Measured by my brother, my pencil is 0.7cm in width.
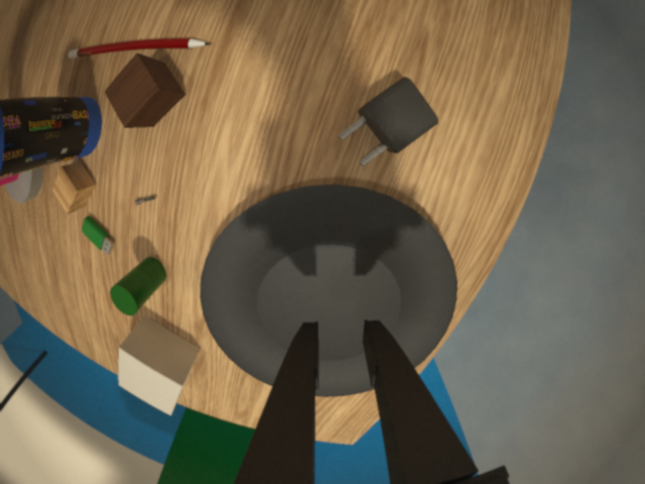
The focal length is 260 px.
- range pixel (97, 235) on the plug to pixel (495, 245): 32.5cm
